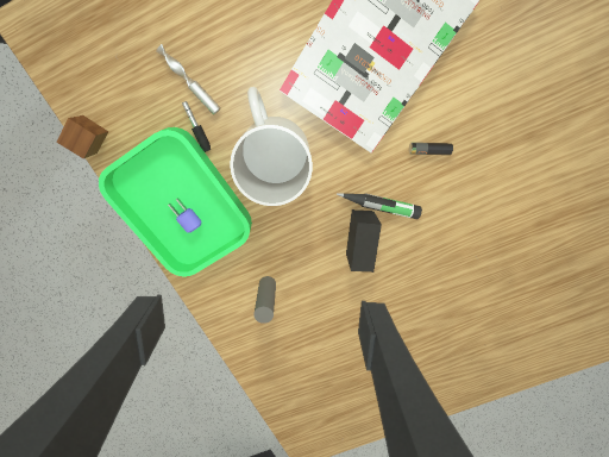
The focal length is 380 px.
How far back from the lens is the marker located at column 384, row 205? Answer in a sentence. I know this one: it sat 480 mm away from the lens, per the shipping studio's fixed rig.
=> The camera is 480 mm from the marker located at column 384, row 205.
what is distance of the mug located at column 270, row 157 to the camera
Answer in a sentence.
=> The camera is 468 mm from the mug located at column 270, row 157.
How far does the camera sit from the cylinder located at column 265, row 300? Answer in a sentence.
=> It's 477 mm away.
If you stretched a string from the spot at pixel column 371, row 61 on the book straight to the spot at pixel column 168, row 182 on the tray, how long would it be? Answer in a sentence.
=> I get 280 mm.
